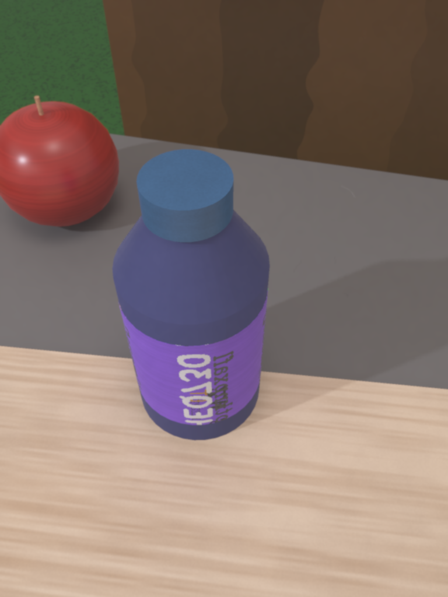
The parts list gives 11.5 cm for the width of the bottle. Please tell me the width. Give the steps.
True span ≈ 11.5 cm (as stated)
No estimate is needed, so the answer is 11.5 cm.
